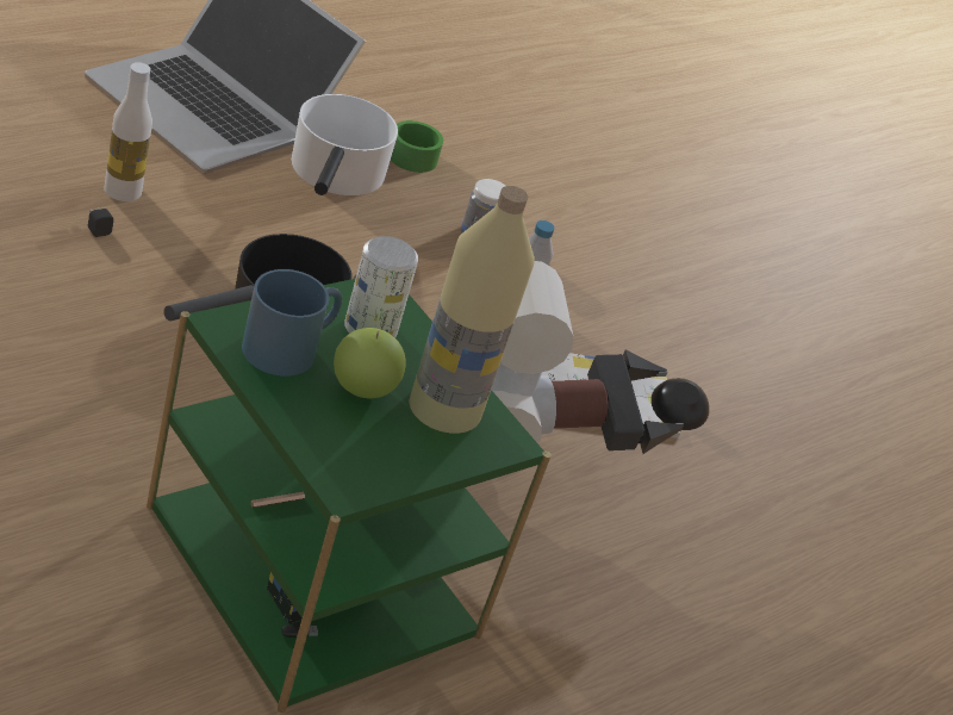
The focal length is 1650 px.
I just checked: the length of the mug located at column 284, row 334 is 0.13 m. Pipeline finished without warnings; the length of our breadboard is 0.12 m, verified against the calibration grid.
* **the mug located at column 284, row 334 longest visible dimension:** 0.13 m
